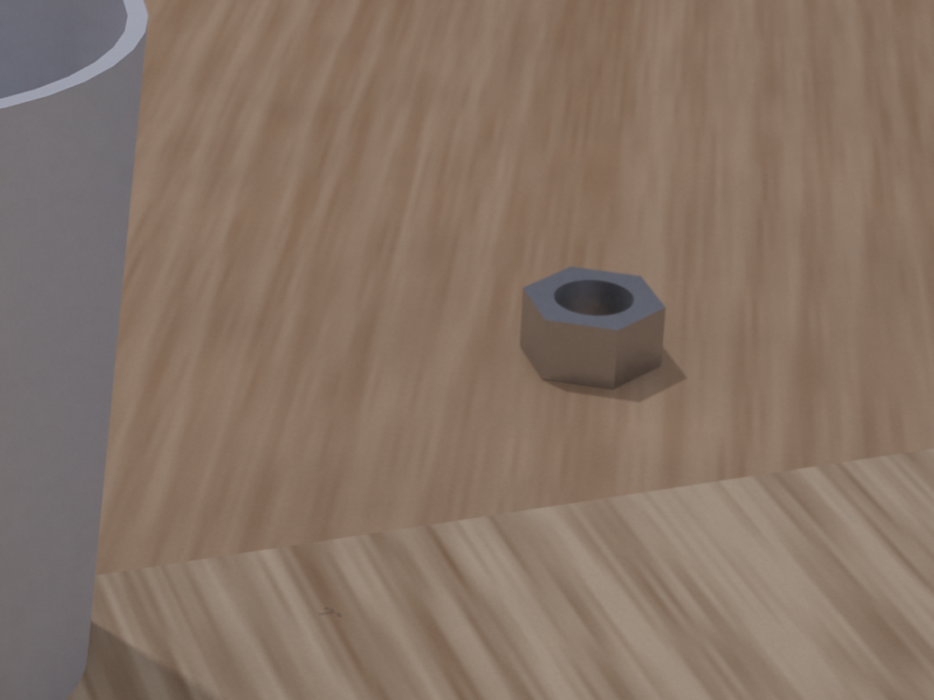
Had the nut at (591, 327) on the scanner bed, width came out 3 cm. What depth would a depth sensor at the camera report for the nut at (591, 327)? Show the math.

Physical size ≈ 3.0 cm (your figure)
Edge pixels: (520, 322), (663, 333)
Size in the image = √((663 − 520)² + (333 − 322)²) = 143 px
Focal length ≈ 2700 px
Distance = focal length × physical size / size in the image = 2700 × 3.0 / 143 = 56.6 cm
